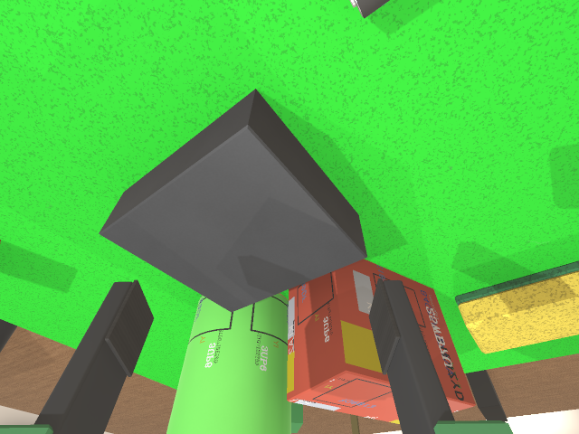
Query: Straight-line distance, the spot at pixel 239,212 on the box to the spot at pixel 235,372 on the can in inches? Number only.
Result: 4
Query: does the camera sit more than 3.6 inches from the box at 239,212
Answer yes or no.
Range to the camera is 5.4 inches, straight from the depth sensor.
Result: yes
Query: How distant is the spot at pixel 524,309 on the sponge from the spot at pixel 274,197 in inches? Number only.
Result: 7.5
